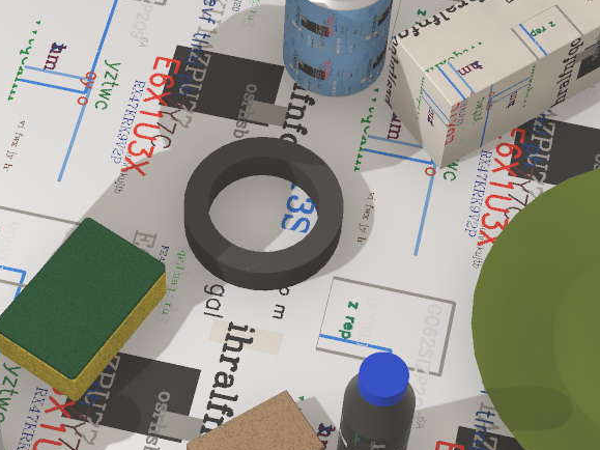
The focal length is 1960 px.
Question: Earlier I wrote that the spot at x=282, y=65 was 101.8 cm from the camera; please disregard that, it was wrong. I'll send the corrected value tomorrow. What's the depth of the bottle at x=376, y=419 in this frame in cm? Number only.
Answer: 117.8

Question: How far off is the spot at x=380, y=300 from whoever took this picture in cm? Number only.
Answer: 132.1

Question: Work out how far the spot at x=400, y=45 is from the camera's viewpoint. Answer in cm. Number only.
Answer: 133.4

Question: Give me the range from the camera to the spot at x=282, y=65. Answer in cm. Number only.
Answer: 141.8

